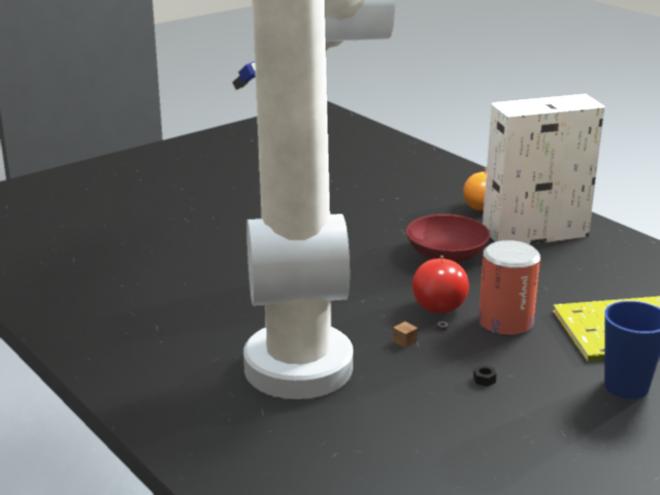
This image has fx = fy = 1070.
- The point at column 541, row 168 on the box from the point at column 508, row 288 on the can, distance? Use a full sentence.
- Taking depth into account, the point at column 541, row 168 on the box and the point at column 508, row 288 on the can are 1 ft apart.
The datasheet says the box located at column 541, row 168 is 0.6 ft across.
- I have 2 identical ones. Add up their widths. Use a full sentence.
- That would be 1.2 ft.
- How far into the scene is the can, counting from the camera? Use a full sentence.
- In camera coordinates, the can has a depth of 5 ft.
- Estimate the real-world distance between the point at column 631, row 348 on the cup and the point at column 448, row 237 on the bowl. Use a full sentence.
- The 3D distance between the point at column 631, row 348 on the cup and the point at column 448, row 237 on the bowl comes to 1.7 ft.
